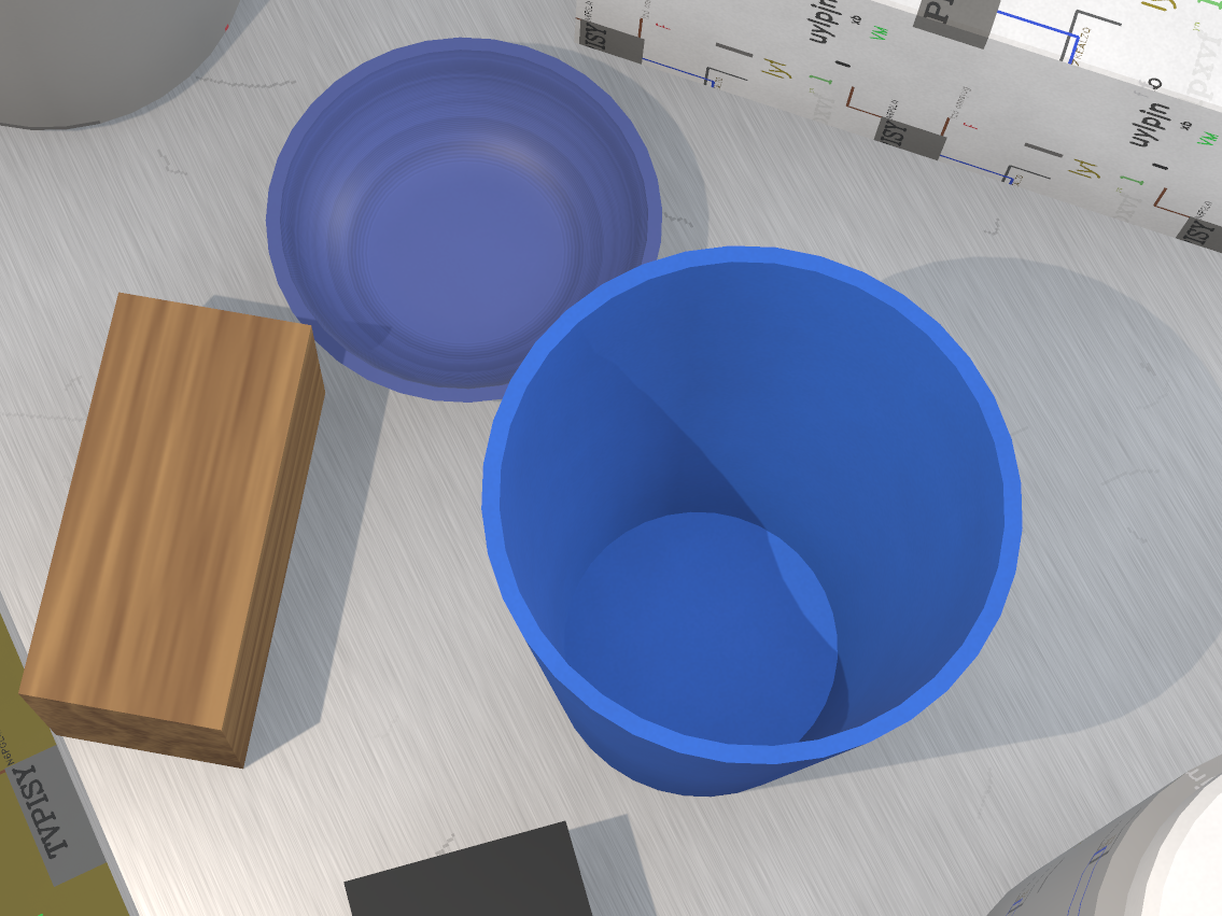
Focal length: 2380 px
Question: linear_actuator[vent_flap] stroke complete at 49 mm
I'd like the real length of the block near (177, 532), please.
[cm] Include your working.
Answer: Distance ≈ 48.1 cm
Opposite edges: (127, 747), (222, 310)
Size in the image = √((222 - 127)² + (747 - 310)²) = 447 px
True size = distance × size in the image / focal length = 48.1 × 447 / 2380 = 9.0 cm
